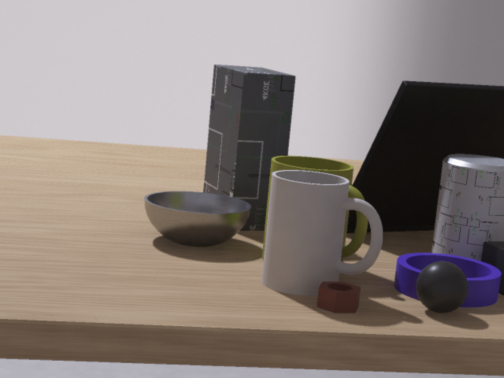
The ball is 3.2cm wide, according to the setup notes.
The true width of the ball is 3.2cm.
